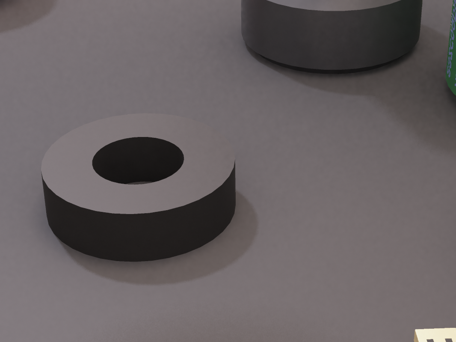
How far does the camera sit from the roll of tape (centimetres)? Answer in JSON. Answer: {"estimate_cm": 35.5}
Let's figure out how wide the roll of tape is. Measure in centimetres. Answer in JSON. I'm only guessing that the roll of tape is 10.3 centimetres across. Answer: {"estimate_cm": 6.5}
